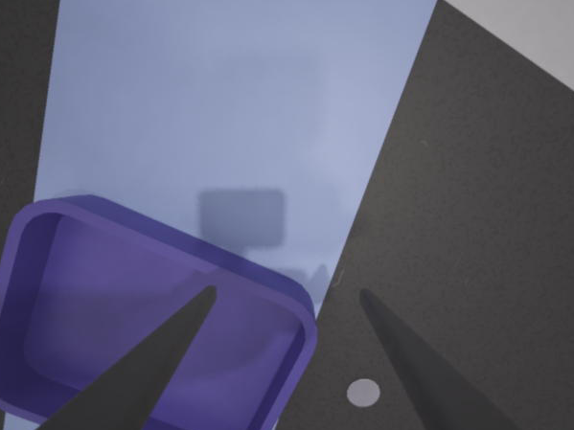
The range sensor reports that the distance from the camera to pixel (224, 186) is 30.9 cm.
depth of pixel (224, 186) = 30.9 cm
